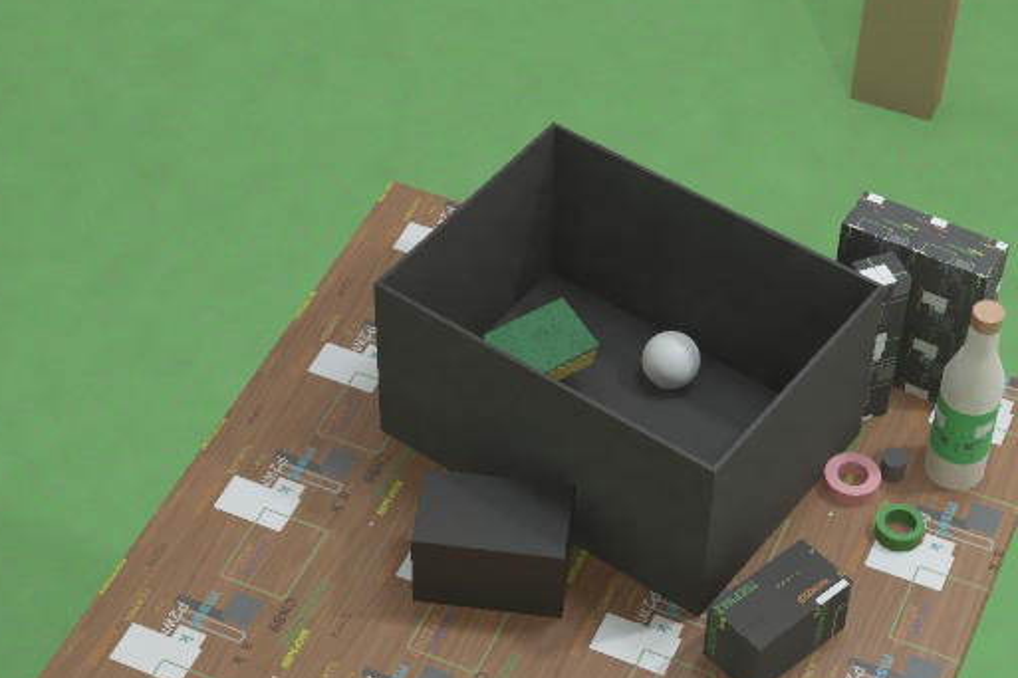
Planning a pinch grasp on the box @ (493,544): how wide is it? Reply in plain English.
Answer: The true width of the box @ (493,544) is 0.15 m.
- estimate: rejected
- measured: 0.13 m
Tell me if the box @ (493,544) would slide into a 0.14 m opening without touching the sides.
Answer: Yes.
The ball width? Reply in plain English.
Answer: The span of the ball from edge to edge is 0.05 m.
